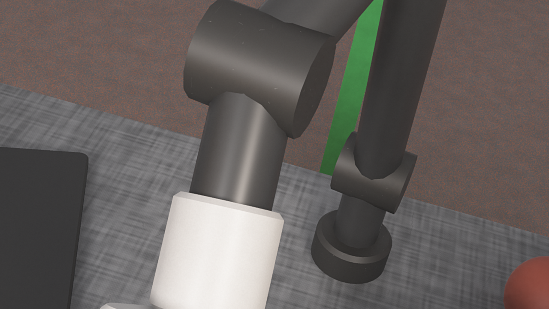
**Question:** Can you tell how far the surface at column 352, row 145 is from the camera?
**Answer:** Around 716 mm.

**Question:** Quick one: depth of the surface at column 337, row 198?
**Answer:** The depth is 866 mm.

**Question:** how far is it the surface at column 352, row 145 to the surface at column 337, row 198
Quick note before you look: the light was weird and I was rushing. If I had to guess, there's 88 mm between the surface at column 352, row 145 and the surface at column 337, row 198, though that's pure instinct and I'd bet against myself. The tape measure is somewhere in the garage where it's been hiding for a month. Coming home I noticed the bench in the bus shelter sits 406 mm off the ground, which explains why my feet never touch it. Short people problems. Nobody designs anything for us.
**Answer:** Around 160 mm, point to point.

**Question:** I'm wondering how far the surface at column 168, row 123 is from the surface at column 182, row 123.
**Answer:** It comes to 42 mm.

